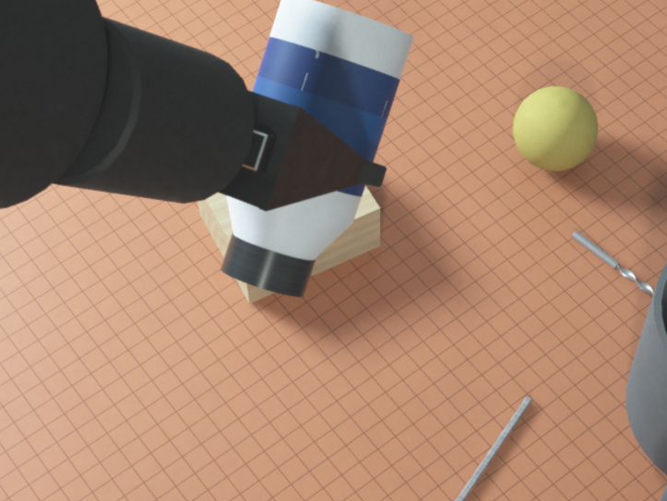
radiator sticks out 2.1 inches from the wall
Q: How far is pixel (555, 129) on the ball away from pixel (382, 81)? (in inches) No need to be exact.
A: As the crow flies, pixel (555, 129) on the ball to pixel (382, 81) is 8 inches.
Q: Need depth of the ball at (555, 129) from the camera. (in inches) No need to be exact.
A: The camera sees the ball at (555, 129) at a depth of 26 inches.
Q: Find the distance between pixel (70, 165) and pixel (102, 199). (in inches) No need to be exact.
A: The distance from pixel (70, 165) to pixel (102, 199) is 14 inches.
